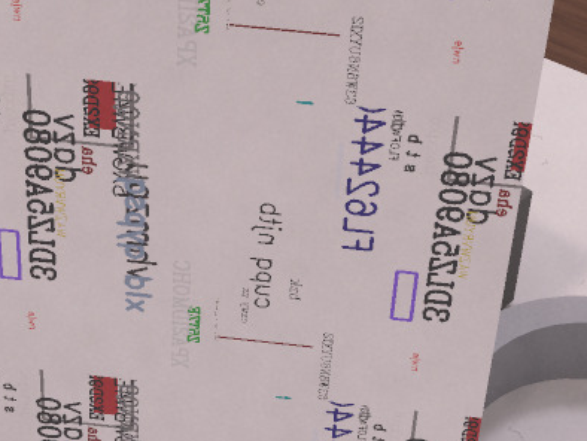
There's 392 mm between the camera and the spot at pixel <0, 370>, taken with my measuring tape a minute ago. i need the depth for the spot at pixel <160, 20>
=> Depth: 334 mm.
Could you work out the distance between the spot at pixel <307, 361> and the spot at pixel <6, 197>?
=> I get 63 mm.
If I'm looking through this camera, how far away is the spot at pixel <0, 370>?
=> It's 392 mm, as stated.
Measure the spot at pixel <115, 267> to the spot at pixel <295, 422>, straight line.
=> It comes to 49 mm.
